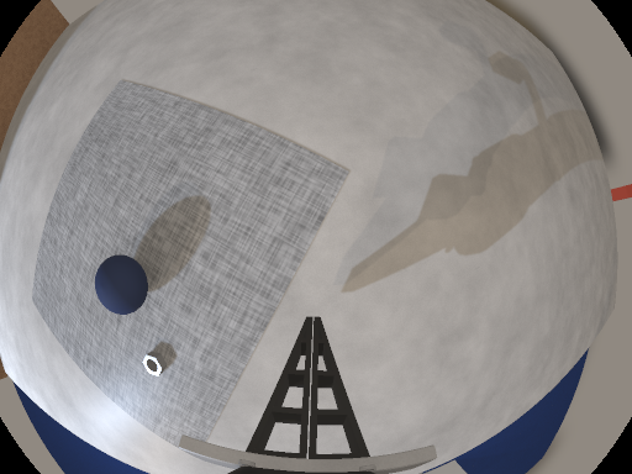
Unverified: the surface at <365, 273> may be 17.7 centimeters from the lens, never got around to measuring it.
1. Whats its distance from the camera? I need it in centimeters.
Approx. 14.5 centimeters
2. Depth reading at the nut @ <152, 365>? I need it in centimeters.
Approx. 12 centimeters
